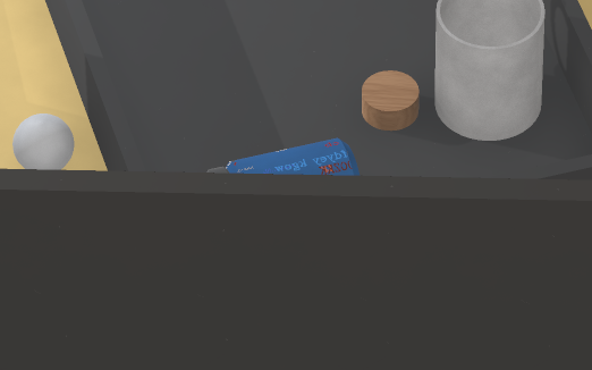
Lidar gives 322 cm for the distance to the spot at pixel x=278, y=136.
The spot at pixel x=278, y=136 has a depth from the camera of 322 cm.
